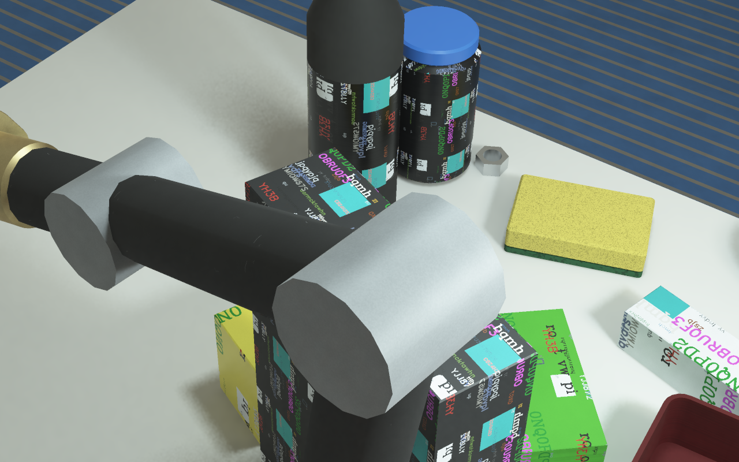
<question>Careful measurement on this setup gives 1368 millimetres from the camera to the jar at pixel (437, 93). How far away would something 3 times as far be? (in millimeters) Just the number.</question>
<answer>4104</answer>
